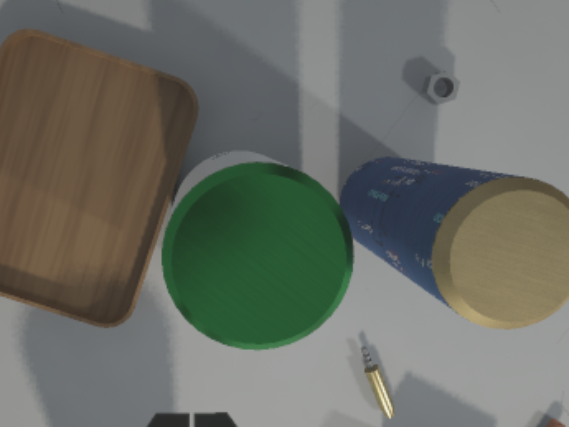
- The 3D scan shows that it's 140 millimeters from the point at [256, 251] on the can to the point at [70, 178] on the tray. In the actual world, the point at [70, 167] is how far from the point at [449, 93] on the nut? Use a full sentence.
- A straight line from the point at [449, 93] on the nut to the point at [70, 167] would be 208 millimeters long.
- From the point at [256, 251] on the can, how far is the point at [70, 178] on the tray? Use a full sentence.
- The segment joining the point at [256, 251] on the can and the point at [70, 178] on the tray has a length of 140 millimeters.
